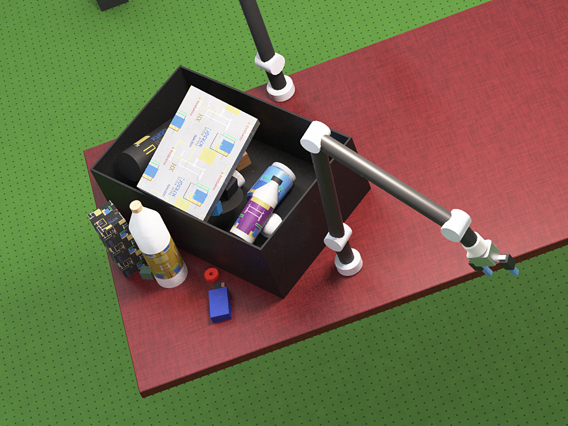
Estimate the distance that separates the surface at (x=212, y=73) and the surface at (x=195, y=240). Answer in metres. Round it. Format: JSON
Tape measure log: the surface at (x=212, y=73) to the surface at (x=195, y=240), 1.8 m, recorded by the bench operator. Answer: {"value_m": 1.8}
